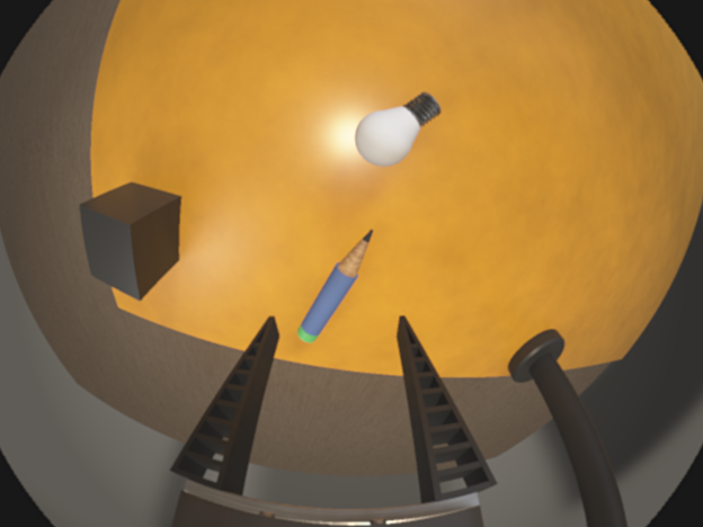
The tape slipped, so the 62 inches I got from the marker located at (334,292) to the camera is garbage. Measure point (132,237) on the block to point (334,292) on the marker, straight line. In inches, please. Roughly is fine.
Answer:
~5 inches
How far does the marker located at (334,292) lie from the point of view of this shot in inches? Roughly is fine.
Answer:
~7 inches
